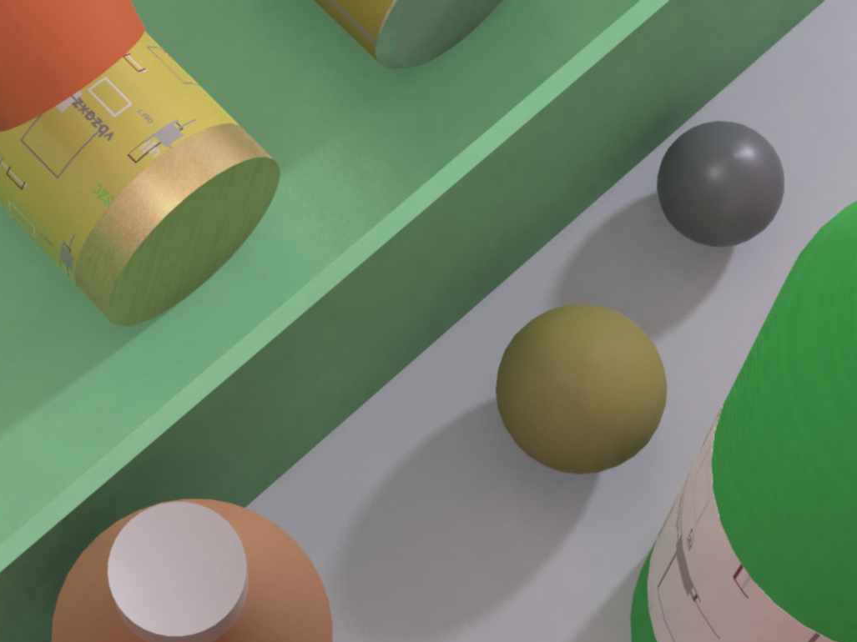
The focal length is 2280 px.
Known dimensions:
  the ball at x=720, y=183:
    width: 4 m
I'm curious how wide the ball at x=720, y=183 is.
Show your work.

4 m can't be right, so I'll go by the picture.
Depth ≈ 71.2 cm
Edge pixels: (657, 183), (783, 183)
Size in the image = 783 - 657 = 126 px
Actual size = depth · size in the image / focal length = 71.2 · 126 / 2280 = 3.9 cm
